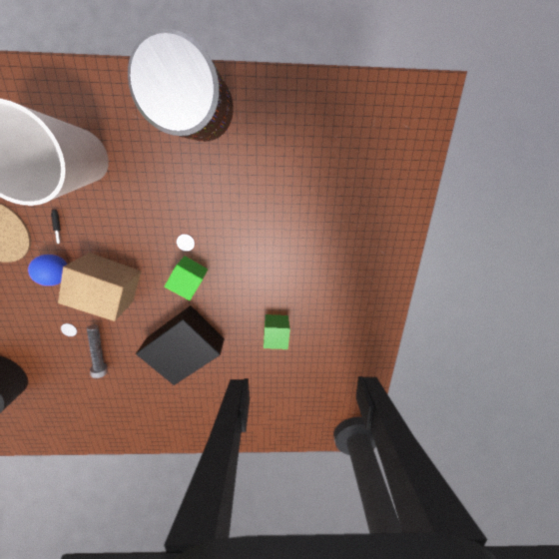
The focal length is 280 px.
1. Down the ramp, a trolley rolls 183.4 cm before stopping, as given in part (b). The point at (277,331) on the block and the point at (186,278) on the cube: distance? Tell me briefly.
About 15.1 cm.
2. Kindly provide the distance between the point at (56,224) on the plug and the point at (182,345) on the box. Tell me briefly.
Straight line: 23.4 cm.
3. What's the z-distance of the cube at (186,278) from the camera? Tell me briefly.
I'd say 37.3 cm.
